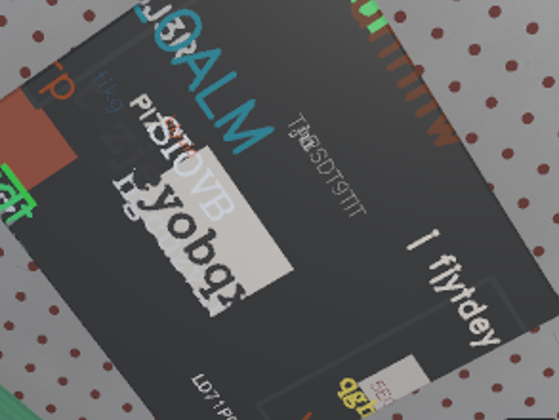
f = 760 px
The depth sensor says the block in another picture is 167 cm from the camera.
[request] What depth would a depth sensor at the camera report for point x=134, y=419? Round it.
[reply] 22 cm
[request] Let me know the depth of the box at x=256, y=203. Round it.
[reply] 17 cm
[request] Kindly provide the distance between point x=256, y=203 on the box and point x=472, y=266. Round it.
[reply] 5 cm
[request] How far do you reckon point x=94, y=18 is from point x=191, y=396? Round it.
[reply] 10 cm
